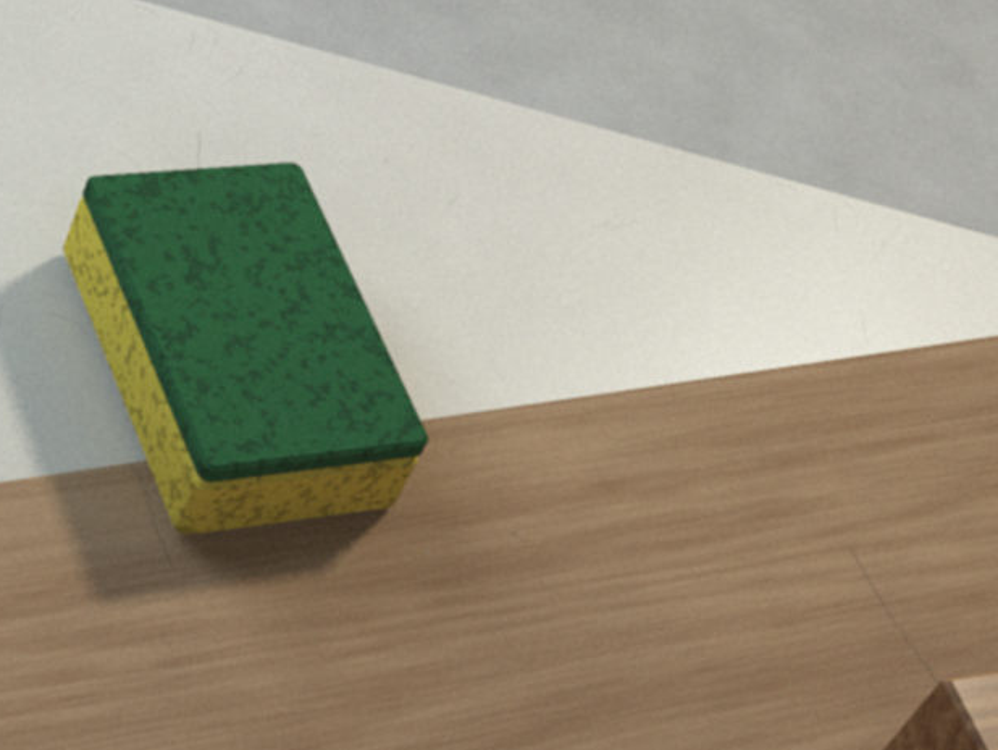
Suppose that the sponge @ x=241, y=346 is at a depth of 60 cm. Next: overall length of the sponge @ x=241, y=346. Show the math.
Depth = 60.0 cm, as given
Edge pixels: (176, 170), (315, 517)
Size in pixels = √((315 − 176)² + (517 − 170)²) = 374 px
Focal length ≈ 2820 px
Physical size = depth × size in pixels ÷ focal length = 60.0 × 374 ÷ 2820 = 8.0 cm
